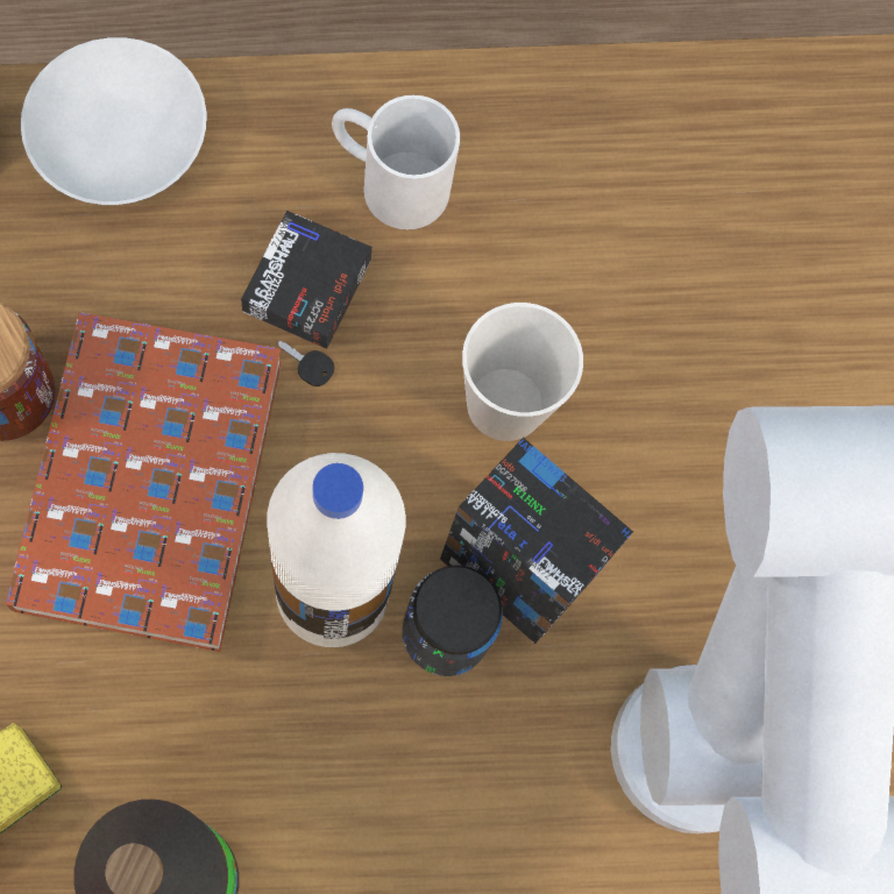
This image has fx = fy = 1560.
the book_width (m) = 0.17
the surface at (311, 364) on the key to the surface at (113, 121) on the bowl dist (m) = 0.28
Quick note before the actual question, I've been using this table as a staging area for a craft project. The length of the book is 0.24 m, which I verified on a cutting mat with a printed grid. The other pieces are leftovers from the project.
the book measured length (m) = 0.24
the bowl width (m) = 0.15
